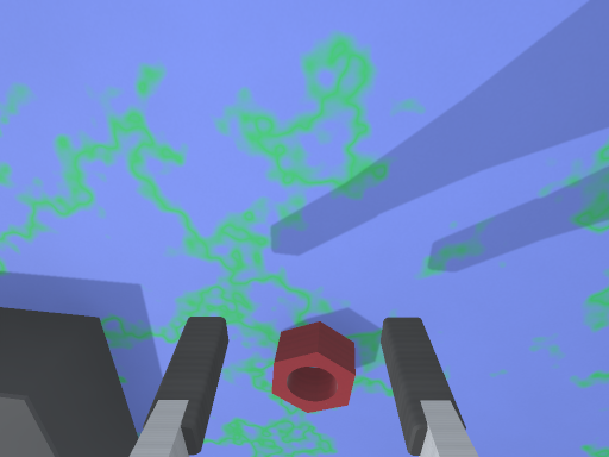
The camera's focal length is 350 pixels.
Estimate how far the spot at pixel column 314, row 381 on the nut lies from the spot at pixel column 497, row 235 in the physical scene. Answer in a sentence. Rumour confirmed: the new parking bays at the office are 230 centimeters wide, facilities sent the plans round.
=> The direct distance between the spot at pixel column 314, row 381 on the nut and the spot at pixel column 497, row 235 works out to 7.7 centimeters.
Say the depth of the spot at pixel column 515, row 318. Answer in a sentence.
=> Measured from the camera, the spot at pixel column 515, row 318 is 10.8 centimeters away.
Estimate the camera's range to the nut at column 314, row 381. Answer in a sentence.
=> Seen from the camera, the nut at column 314, row 381 lies at a depth of 12.2 centimeters.
